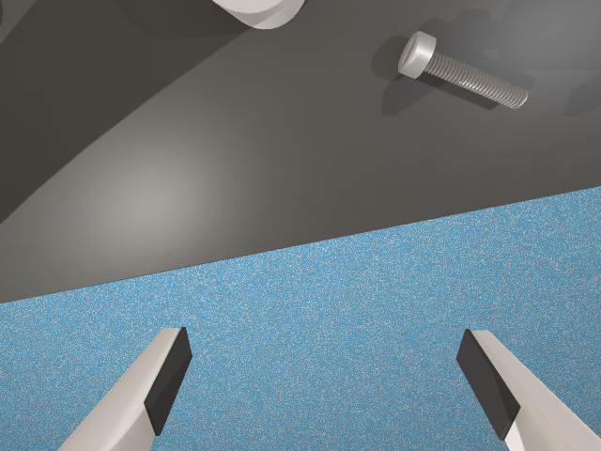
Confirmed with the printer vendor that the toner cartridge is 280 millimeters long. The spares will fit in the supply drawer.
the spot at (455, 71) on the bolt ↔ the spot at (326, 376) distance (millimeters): 1306
